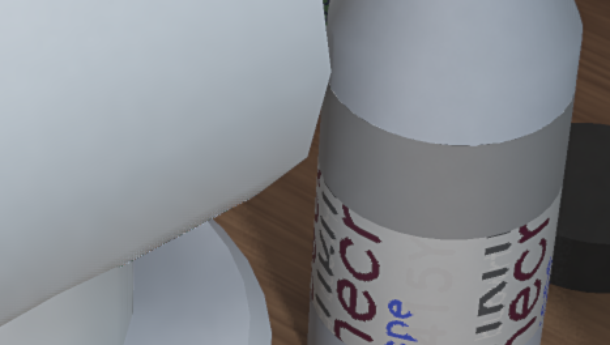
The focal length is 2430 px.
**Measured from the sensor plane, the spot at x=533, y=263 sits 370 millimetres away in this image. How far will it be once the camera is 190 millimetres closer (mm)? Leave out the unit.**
180

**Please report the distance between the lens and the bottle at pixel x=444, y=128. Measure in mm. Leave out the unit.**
347

